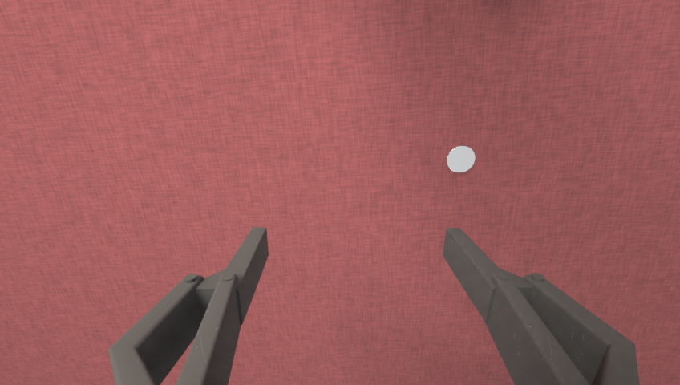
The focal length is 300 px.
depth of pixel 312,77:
235 mm
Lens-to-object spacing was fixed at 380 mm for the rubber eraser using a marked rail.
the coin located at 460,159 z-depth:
252 mm
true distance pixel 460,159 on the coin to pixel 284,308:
226 mm
